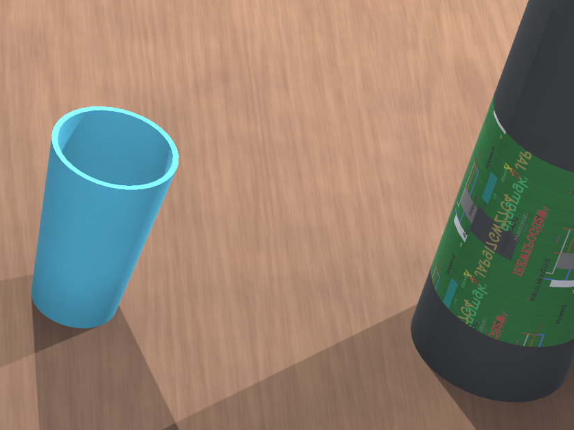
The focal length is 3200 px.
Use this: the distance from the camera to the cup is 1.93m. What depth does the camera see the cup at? The depth is 1.93m.
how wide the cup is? 0.07m wide.
